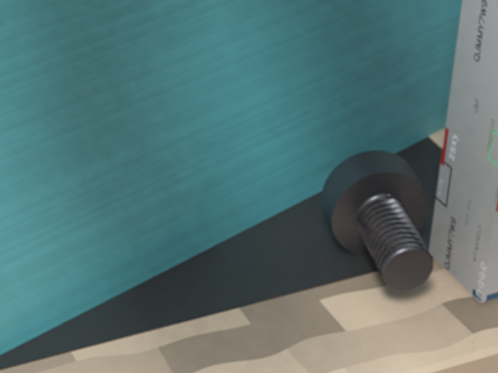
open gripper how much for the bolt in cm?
Roughly 3.7 centimetres
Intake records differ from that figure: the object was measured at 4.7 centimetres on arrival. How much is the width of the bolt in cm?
4.7 centimetres
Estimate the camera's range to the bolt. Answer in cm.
Roughly 73 centimetres
